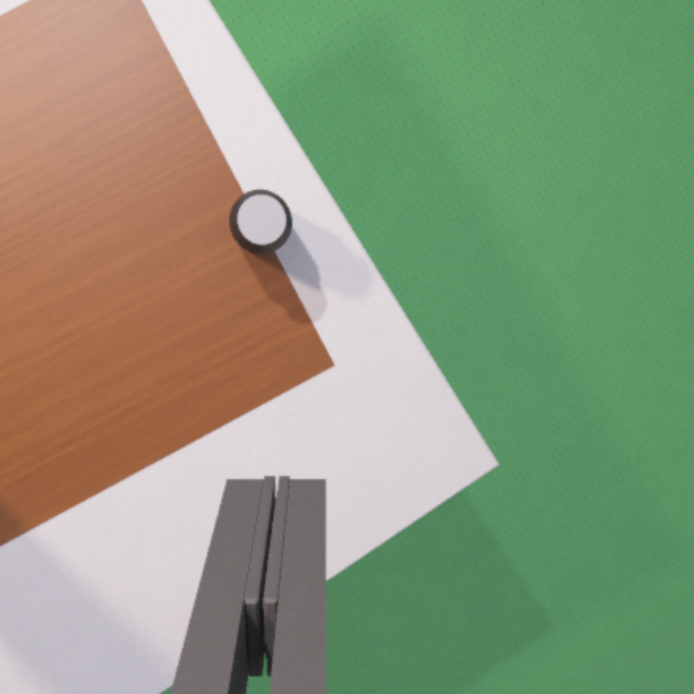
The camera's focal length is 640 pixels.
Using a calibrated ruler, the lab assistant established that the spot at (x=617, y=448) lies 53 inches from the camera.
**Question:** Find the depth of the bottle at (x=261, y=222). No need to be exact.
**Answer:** approx. 13 inches

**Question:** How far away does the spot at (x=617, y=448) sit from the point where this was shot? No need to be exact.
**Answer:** 53 inches

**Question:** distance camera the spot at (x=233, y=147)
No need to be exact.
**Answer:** approx. 16 inches

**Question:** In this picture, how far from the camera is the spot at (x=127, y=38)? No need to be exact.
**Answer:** approx. 15 inches

